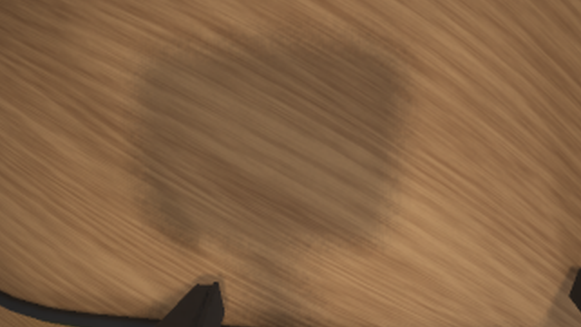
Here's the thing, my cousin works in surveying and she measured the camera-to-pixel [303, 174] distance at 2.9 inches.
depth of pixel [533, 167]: 2.6 inches
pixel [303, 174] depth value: 2.9 inches
